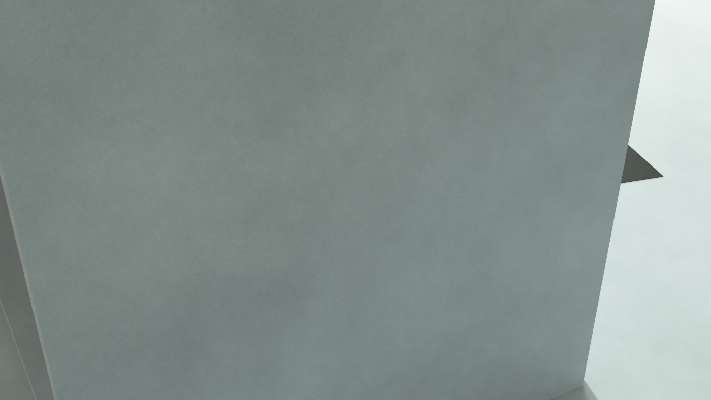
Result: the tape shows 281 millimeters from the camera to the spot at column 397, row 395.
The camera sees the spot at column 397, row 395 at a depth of 281 millimeters.
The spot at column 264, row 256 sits 228 millimeters from the camera.
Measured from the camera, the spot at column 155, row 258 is 211 millimeters away.
